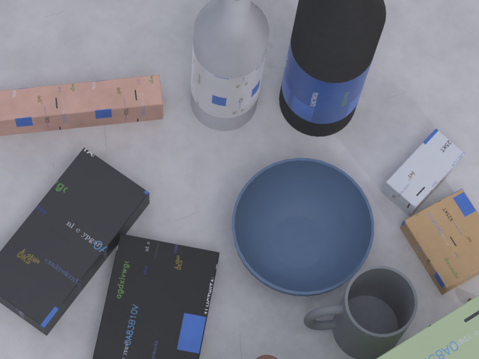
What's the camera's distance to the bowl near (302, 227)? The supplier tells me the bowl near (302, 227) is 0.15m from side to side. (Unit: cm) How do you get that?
Real span ≈ 15.0 cm (as stated)
Opposite edges: (232, 227), (374, 227)
Apparent span = 374 - 232 = 142 px
Focal length ≈ 1440 px
Distance from the camera = focal length × real span / apparent span = 1440 × 15.0 / 142 = 152.1 cm
